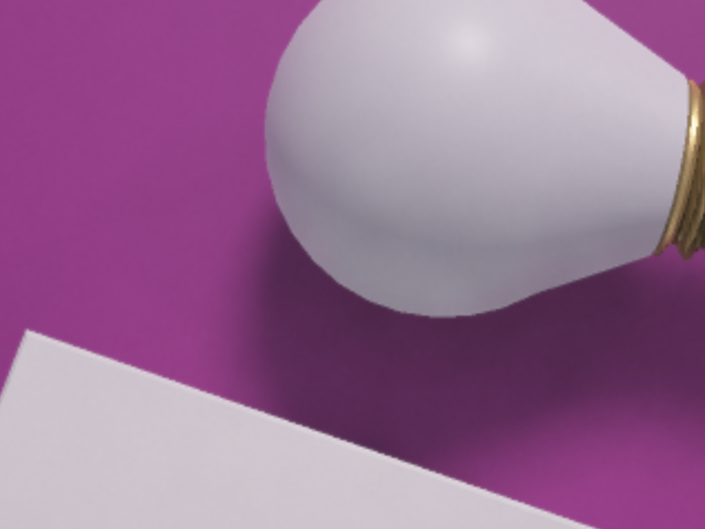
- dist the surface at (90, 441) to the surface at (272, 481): 2.7 cm
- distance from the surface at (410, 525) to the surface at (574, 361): 4.8 cm
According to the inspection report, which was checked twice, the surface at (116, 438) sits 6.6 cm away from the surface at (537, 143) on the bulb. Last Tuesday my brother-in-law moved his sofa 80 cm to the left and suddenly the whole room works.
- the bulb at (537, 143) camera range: 14.5 cm
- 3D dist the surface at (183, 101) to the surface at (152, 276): 2.9 cm
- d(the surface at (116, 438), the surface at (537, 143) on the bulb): 6.6 cm
